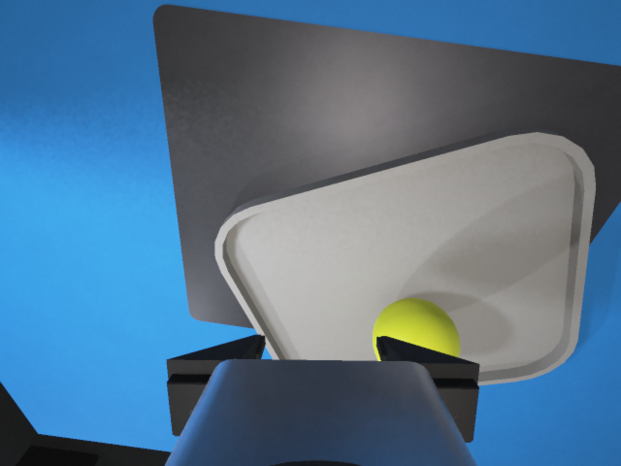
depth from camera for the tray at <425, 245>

about 271 mm

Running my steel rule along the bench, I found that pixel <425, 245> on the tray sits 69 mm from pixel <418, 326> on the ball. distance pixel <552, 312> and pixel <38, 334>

about 577 mm

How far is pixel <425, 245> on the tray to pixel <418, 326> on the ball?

69 mm

